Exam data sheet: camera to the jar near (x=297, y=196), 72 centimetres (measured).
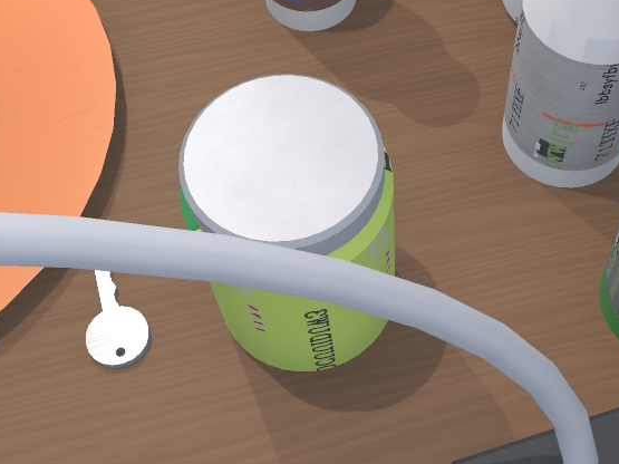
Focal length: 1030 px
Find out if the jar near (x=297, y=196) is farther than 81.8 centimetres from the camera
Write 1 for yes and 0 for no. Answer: 0
